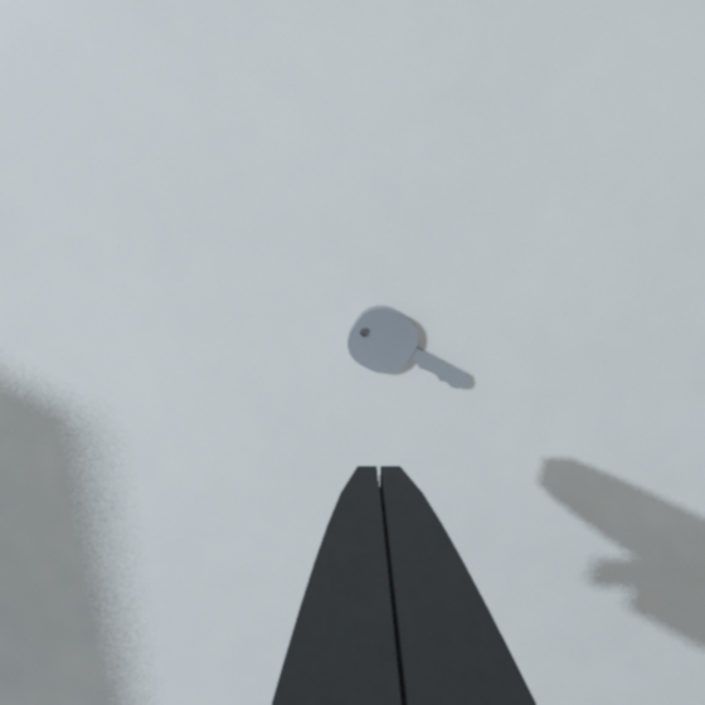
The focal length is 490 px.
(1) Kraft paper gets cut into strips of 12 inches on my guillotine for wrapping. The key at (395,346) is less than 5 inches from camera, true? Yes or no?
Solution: no
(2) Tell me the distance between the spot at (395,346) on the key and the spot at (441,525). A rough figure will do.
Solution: Looks like 3 inches.
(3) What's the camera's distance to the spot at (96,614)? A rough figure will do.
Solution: About 10 inches from the camera.
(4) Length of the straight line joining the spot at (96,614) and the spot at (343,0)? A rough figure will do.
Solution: It comes to 11 inches.
